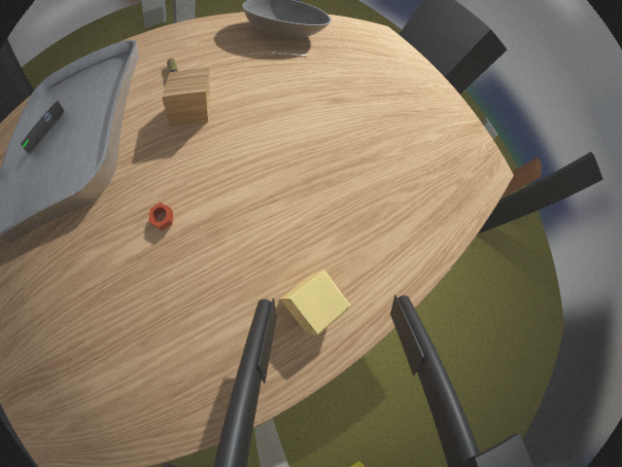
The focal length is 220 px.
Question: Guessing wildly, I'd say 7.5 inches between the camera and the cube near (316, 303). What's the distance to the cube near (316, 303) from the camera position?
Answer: 4.9 inches.

